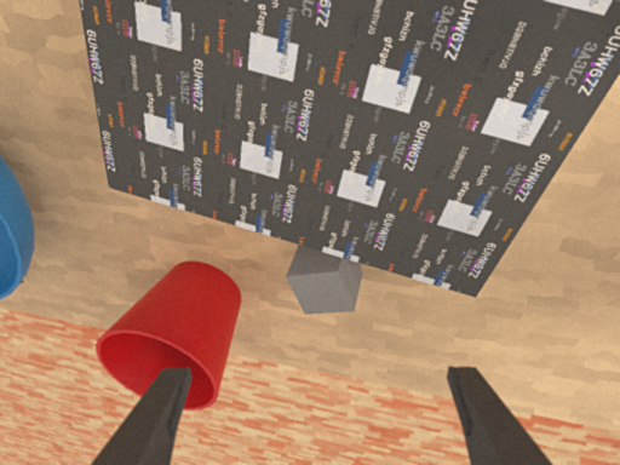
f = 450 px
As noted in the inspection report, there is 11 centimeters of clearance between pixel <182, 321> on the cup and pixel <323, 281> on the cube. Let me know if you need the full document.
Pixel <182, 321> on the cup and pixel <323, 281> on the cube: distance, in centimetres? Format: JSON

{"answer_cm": 11}

